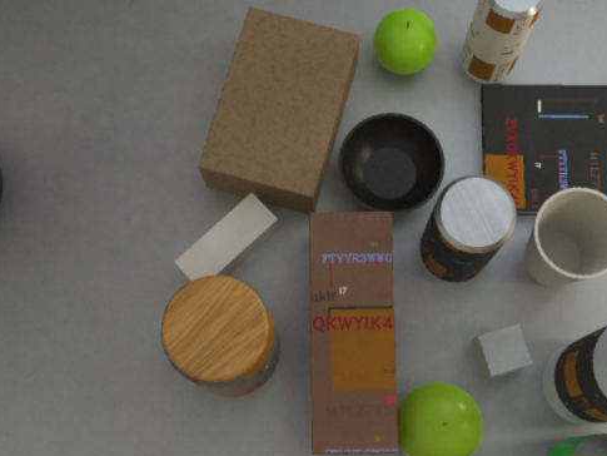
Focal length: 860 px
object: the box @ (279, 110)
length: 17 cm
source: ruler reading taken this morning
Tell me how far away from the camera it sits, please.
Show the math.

Real size = 17.0 cm (your figure)
Opposite edges: (254, 194), (305, 21)
Apparent size = √((305 − 254)² + (194 − 21)²) = 180 px
Depth = focal length × real size / apparent size = 860 × 17.0 / 180 = 81.2 cm
